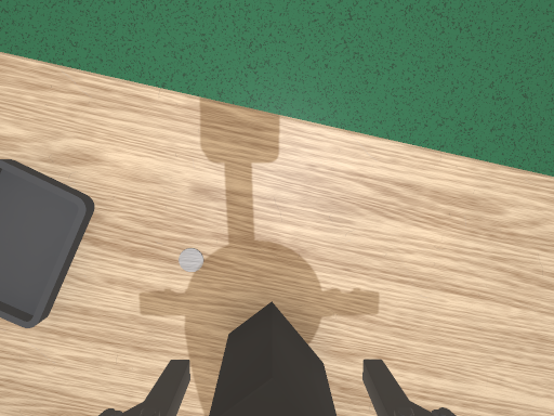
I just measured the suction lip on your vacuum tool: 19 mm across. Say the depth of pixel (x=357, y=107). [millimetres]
1062 mm
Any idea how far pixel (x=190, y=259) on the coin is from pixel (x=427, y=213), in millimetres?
184 mm
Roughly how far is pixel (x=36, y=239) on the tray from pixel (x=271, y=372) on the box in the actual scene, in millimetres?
202 mm
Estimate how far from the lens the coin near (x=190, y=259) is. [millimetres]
260 mm
